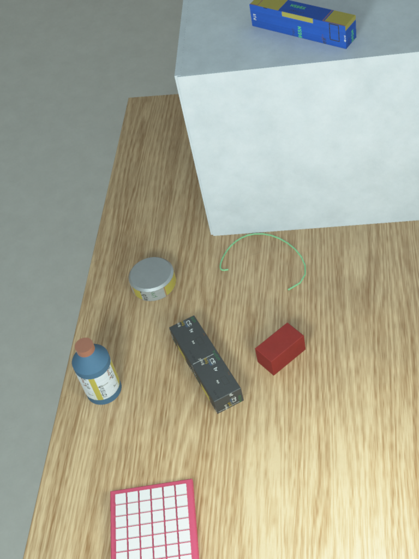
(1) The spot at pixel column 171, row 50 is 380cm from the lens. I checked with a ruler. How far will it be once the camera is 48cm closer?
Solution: 332cm
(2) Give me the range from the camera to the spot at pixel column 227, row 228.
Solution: approx. 182cm
